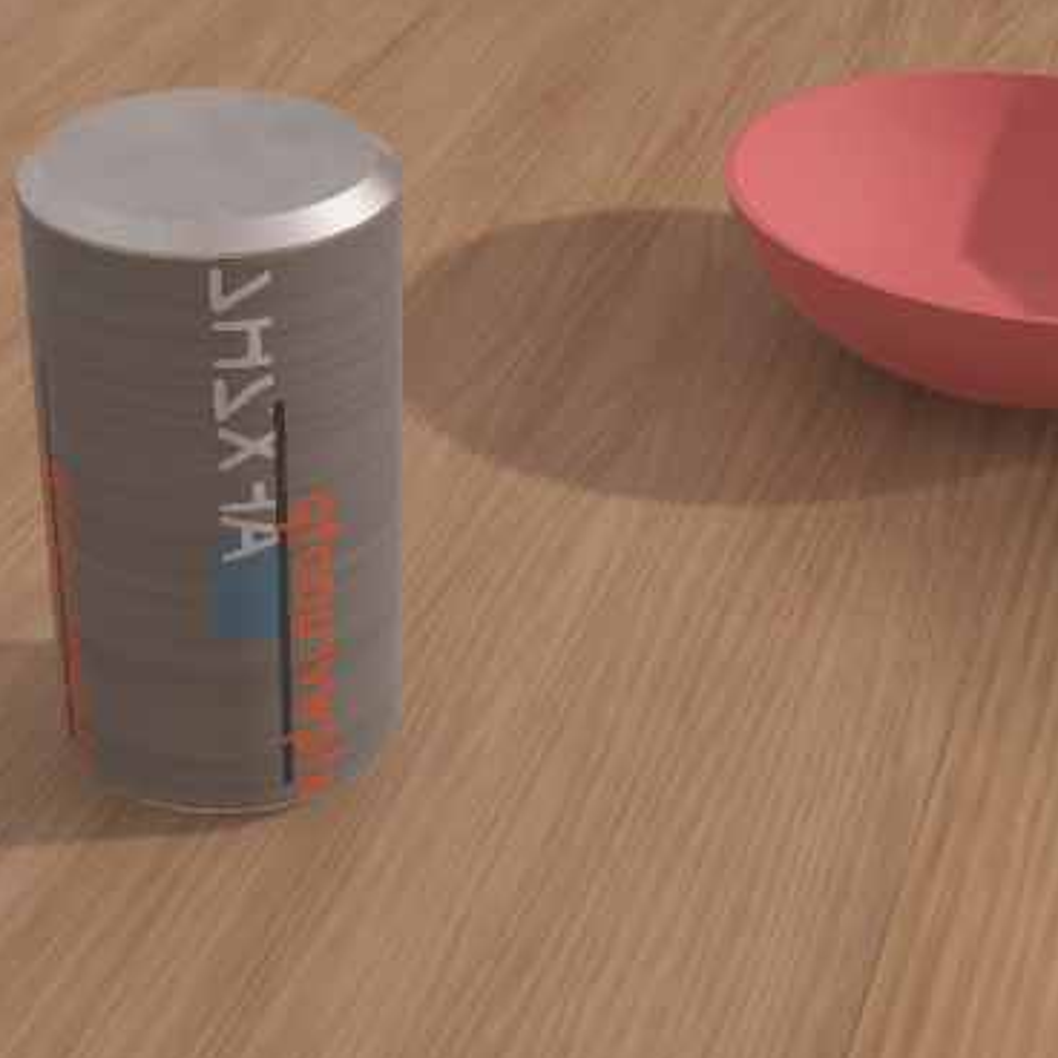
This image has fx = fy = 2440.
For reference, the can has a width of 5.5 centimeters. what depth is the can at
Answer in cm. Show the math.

Physical size ≈ 5.5 cm, as given
Edges: (38, 452), (401, 452)
Size in pixels = 401 - 38 = 363 px
Distance from the camera = focal length * physical size / size in pixels = 2440 * 5.5 / 363 = 37.0 cm
